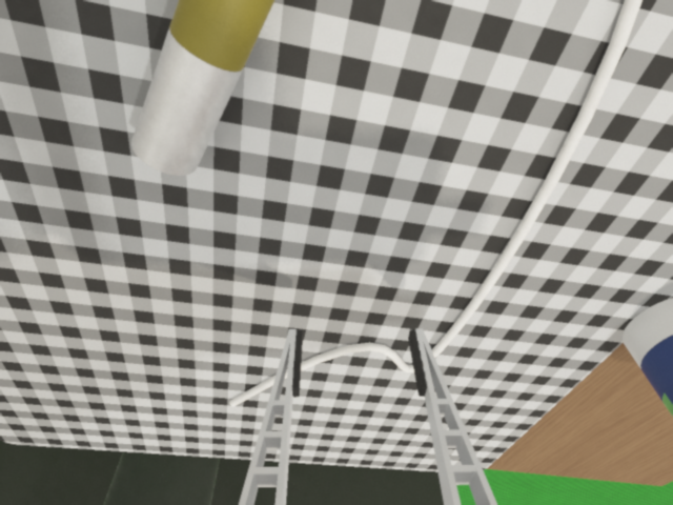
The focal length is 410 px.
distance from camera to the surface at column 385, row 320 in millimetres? Its depth is about 182 millimeters.
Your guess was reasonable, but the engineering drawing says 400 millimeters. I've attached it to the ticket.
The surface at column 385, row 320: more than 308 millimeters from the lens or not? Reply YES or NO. YES.
